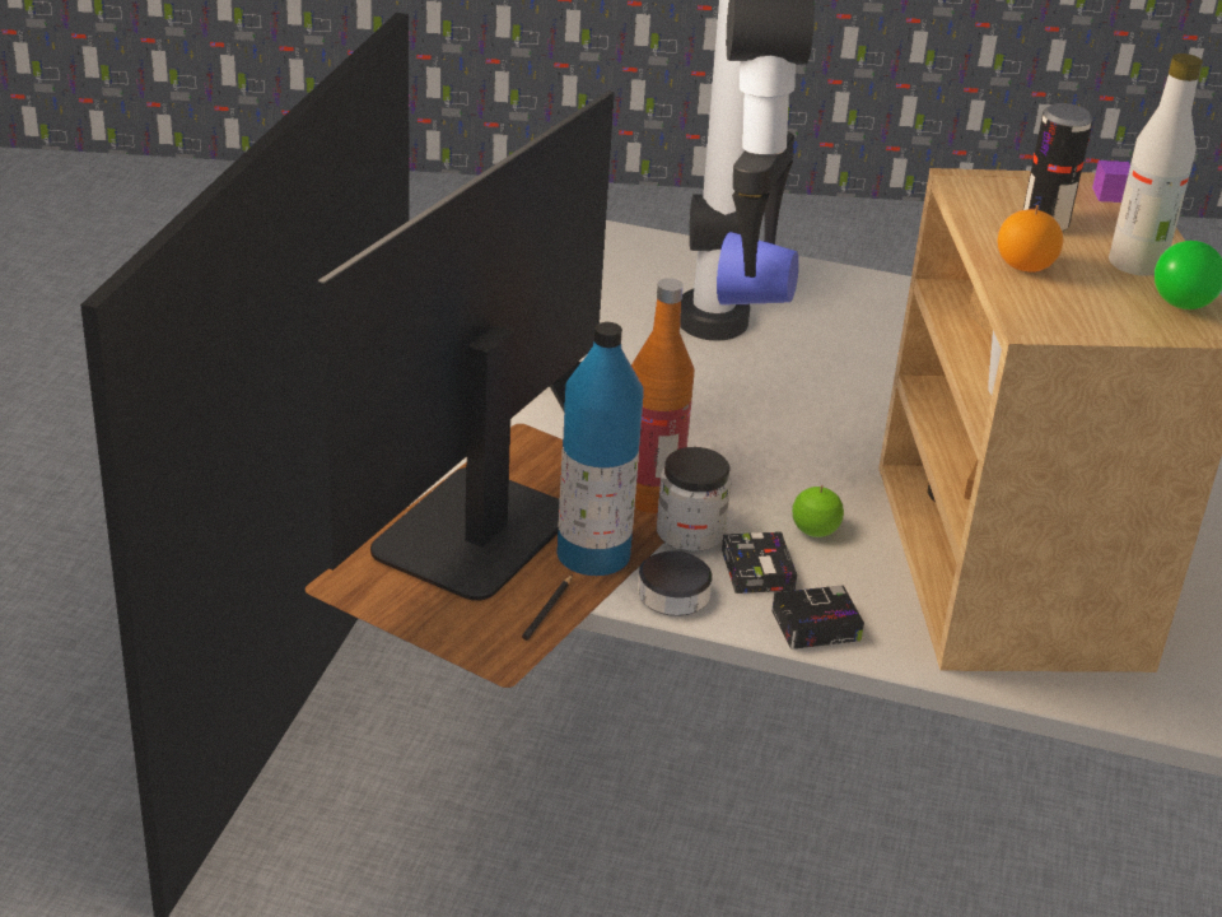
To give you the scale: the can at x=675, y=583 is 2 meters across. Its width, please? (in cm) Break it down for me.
2 meters can't be right, so I'll go by the picture.
Depth ≈ 211.7 cm
Endpoints: (638, 583), (710, 583)
Span in the image = 710 - 638 = 72 px
Focal length ≈ 1850 px
Physical span = depth × span in the image / focal length = 211.7 × 72 / 1850 = 8.2 cm
